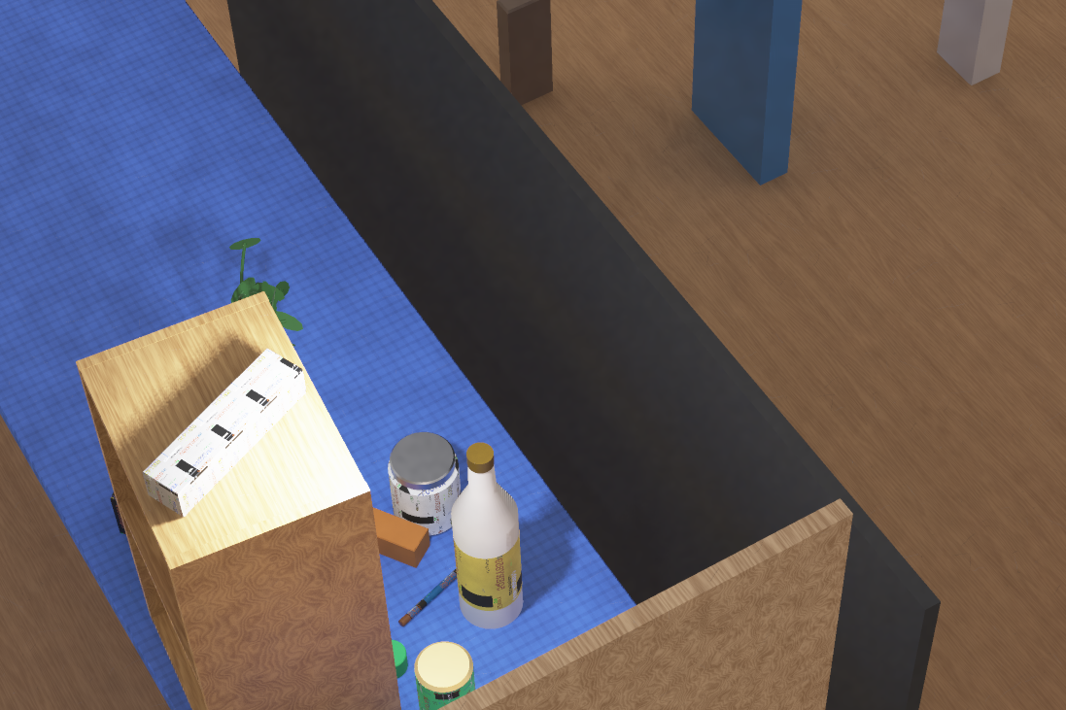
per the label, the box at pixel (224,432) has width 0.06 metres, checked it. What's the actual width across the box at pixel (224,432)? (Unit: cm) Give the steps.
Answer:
Real span ≈ 6.0 cm (given)
There's nothing to calculate: the width is 6.0 cm.
